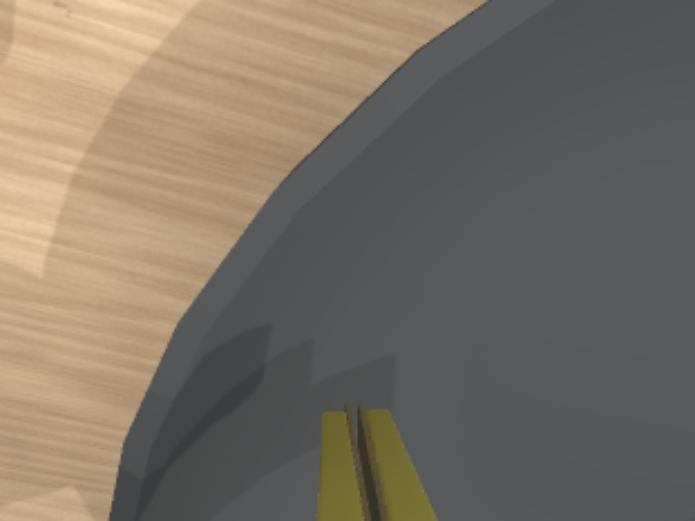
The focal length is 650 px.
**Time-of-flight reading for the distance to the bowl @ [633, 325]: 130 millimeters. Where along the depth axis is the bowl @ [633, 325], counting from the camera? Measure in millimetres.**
130 millimeters.

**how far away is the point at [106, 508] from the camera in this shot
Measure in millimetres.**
147 millimeters.

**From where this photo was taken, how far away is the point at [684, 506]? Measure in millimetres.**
157 millimeters.

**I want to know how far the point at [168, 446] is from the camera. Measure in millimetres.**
83 millimeters.

